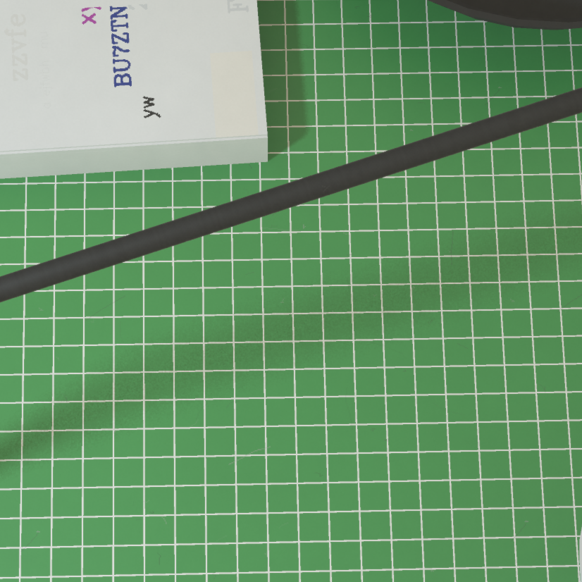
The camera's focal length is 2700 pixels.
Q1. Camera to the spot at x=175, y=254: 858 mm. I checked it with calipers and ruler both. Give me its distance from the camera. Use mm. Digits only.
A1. 858

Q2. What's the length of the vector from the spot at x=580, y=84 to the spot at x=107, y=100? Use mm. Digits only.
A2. 155

